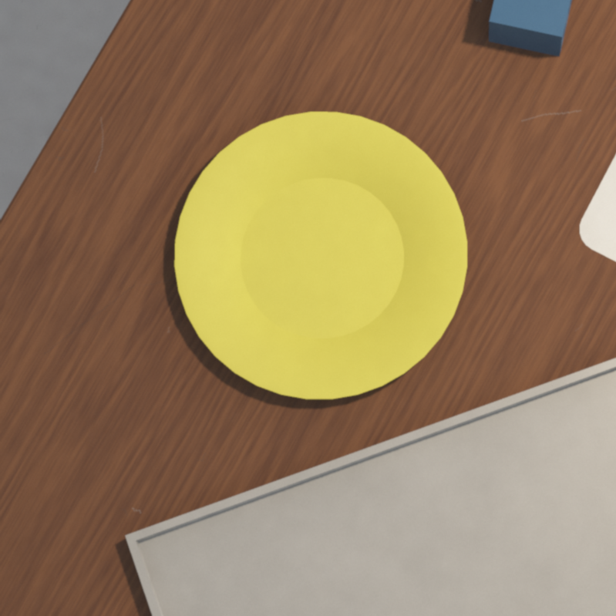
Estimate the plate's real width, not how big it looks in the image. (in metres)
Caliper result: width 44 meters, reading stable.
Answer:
About 0.16 meters, going by the photo. Is 44 meters a typo?
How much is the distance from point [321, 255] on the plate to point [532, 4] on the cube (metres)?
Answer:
0.18 meters
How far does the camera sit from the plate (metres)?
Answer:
1.38 meters
